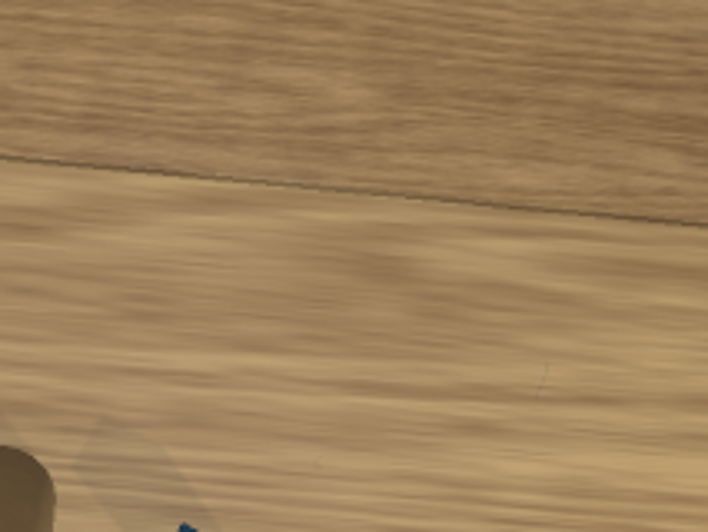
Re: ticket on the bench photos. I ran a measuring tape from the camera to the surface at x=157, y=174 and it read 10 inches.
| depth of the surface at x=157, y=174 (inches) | 10 |
